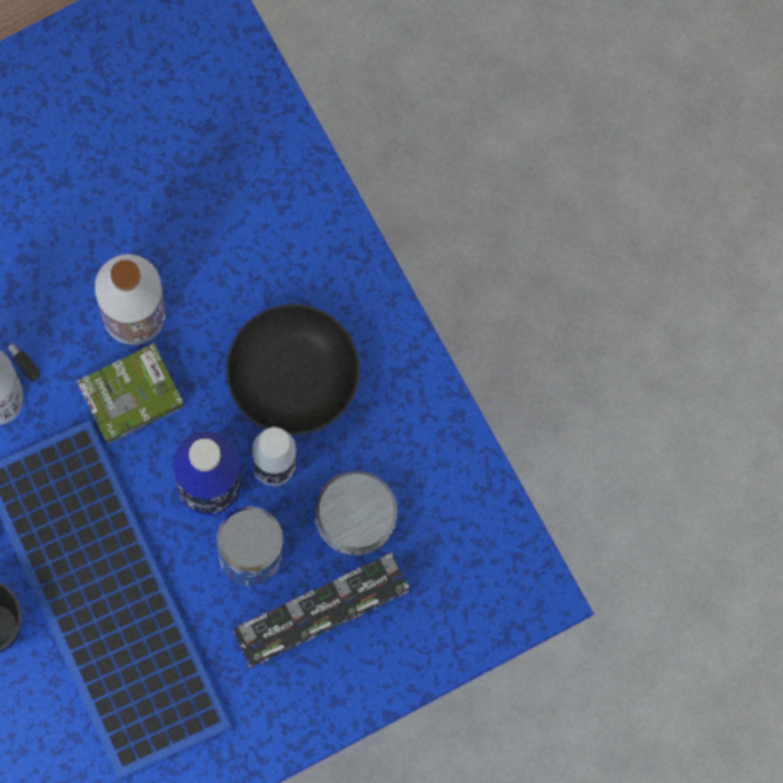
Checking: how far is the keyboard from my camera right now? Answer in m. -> Close to 2.73 m.
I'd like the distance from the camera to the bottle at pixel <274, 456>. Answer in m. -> It's roughly 2.62 m from the lens.
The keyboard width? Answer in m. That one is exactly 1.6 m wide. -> That 1.6 m doesn't fit this picture. I'd estimate 0.13 m.
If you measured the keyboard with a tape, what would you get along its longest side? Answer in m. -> My estimate is 0.36 m.
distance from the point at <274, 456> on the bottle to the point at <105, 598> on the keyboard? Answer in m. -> approx 0.25 m
